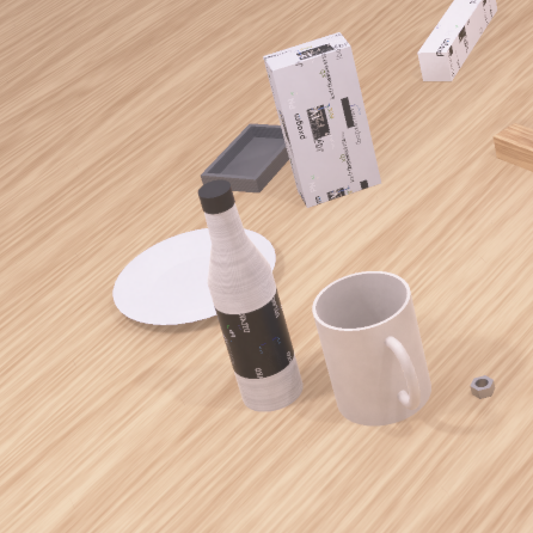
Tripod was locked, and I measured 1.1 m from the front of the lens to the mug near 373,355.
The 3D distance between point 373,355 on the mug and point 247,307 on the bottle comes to 0.1 m.
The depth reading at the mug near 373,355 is 1.1 m.
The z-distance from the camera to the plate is 1.4 m.
